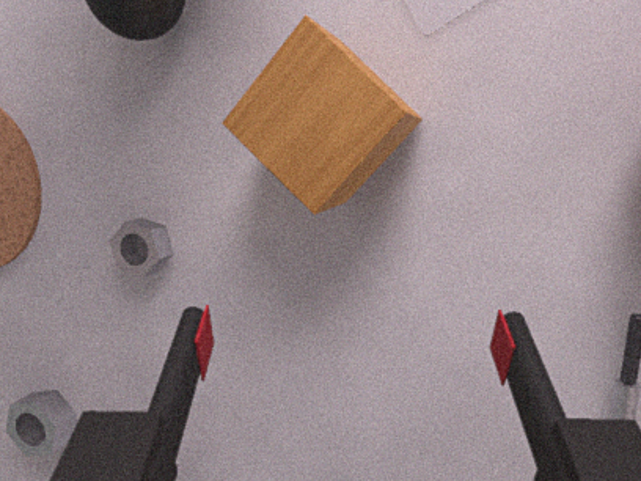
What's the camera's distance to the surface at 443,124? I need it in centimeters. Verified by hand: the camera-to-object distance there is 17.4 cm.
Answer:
17.4
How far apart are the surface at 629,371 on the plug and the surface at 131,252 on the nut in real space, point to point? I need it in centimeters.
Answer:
17.7
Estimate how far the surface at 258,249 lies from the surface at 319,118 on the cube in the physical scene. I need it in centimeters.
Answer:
6.7
